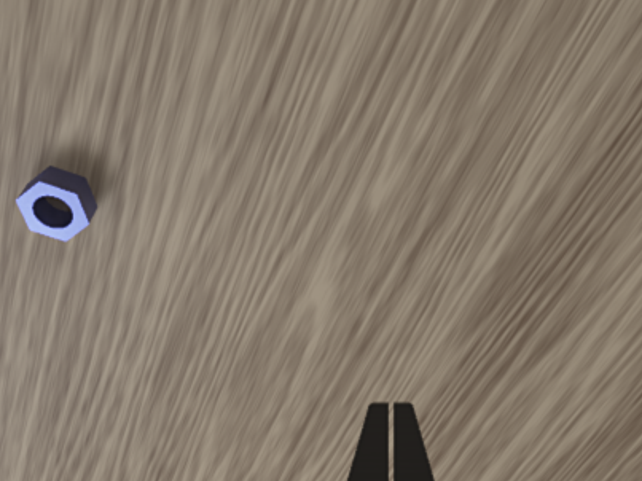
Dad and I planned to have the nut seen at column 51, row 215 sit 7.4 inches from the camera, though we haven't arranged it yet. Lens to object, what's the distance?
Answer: About 8.6 inches.
